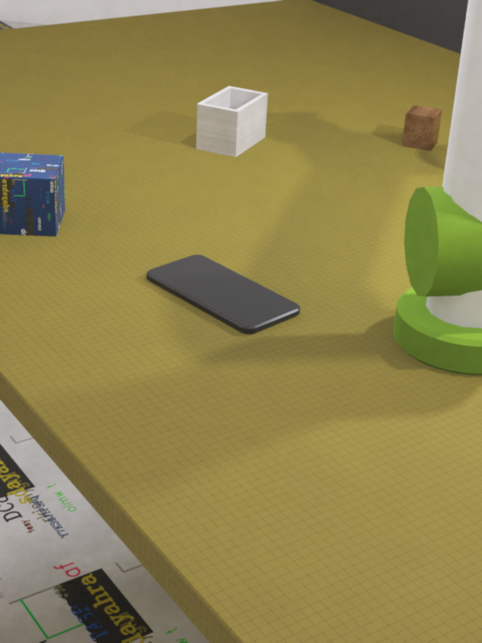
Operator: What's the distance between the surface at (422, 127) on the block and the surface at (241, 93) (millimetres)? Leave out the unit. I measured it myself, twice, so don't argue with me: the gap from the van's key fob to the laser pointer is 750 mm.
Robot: 243
